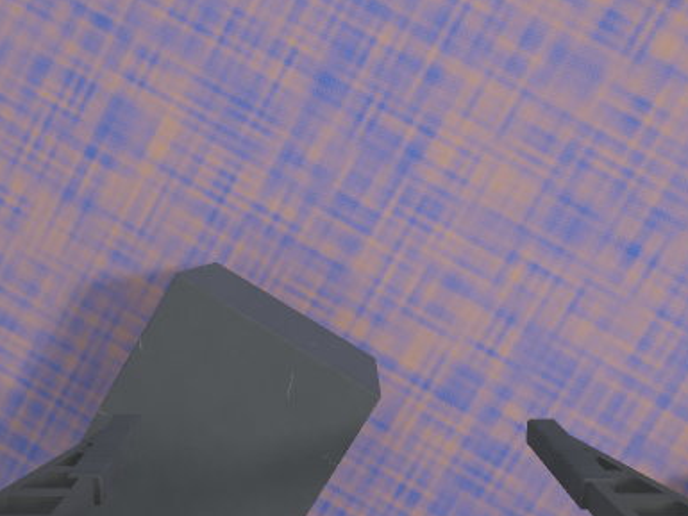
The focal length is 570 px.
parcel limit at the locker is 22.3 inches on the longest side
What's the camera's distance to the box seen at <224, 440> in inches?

~7.6 inches

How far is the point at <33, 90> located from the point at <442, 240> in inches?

~7.4 inches

